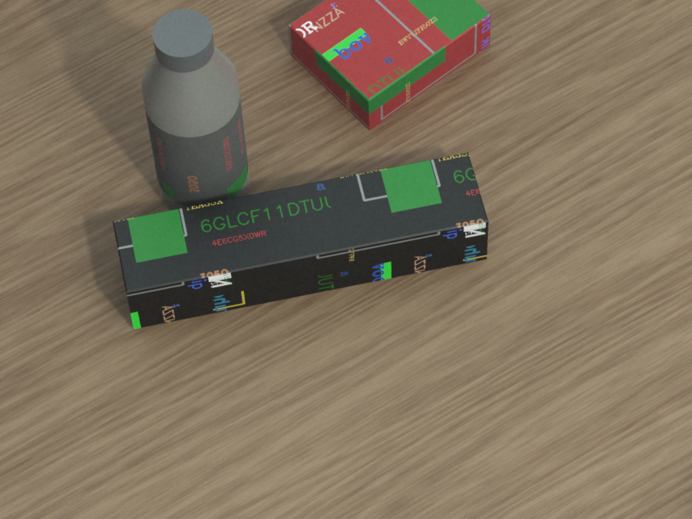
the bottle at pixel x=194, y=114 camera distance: 46.5 in
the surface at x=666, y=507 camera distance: 46 in
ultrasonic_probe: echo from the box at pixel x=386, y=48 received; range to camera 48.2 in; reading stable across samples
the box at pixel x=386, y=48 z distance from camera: 48.2 in
